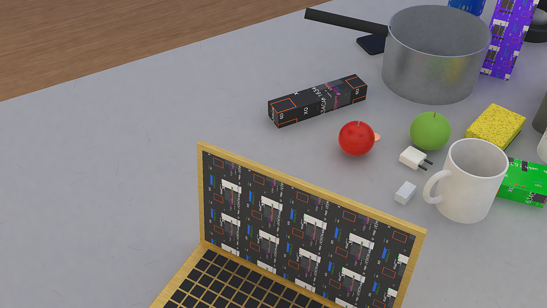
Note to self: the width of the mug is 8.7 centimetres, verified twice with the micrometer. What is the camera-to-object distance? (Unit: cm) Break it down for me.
Physical size = 8.7 cm (as stated)
Endpoints: (444, 163), (494, 196)
Size in pixels = sqrt((494 - 444)**2 + (196 - 163)**2) = 60 px
Focal length ~ 500 px
Distance from the camera = focal length * physical size / size in pixels = 500 * 8.7 / 60 = 72.5 cm
